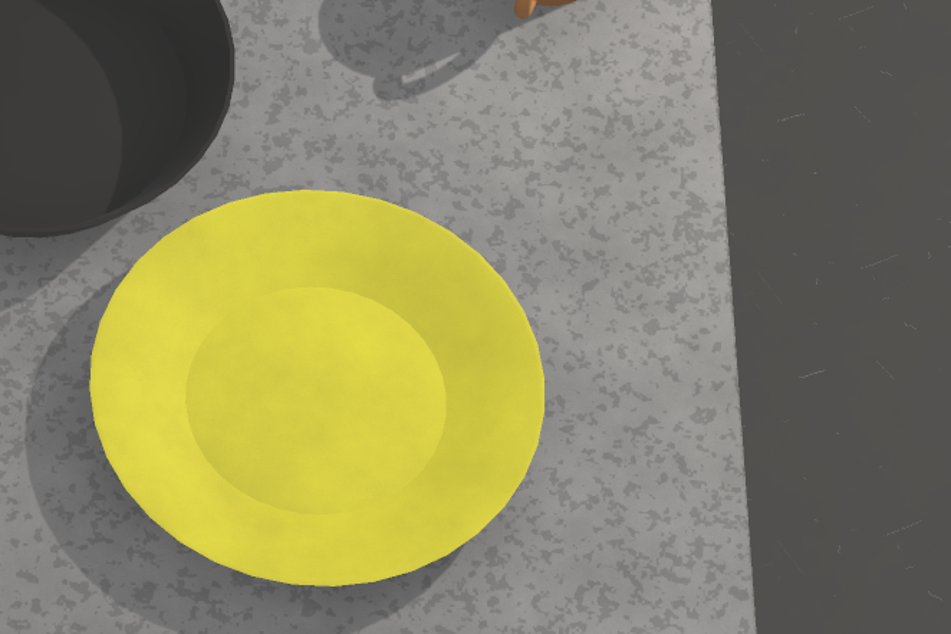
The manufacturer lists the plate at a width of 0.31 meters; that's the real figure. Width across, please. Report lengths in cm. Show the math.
Actual span = 31.0 cm (as stated)
There's nothing to calculate: the width is 31.0 cm.
